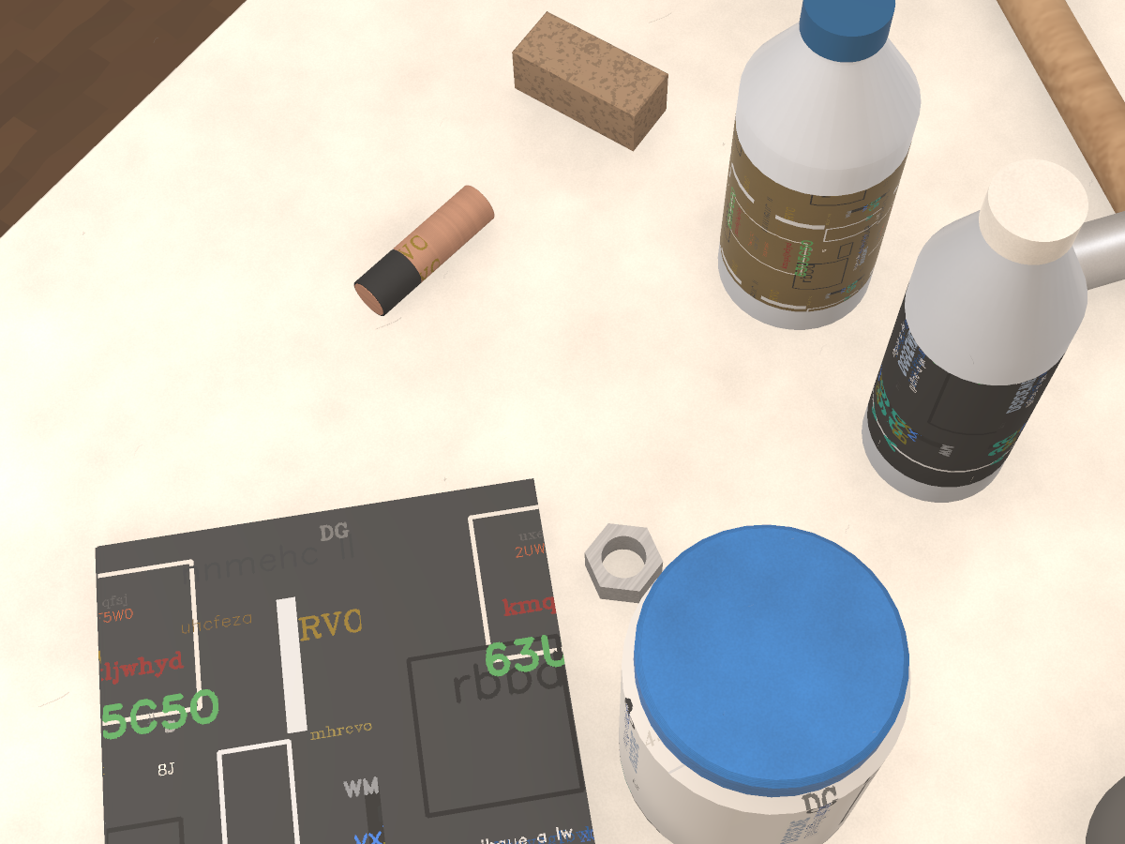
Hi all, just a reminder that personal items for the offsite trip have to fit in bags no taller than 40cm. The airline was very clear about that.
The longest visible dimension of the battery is 6.8cm.
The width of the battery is 1.8cm.
